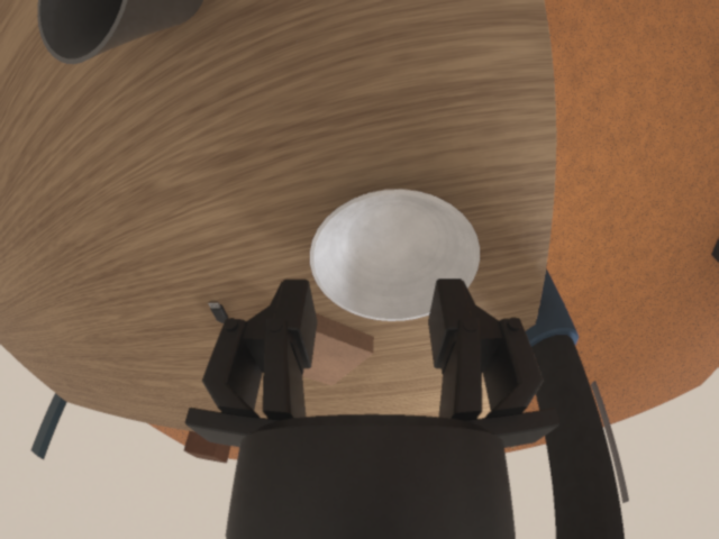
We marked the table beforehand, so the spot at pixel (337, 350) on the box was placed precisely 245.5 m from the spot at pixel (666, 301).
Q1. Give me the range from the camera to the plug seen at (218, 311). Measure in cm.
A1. 35.3 centimeters.

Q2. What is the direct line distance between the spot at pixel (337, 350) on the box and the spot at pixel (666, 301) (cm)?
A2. Roughly 245.5 centimeters. The 245.5 m figure must have the wrong number or unit.

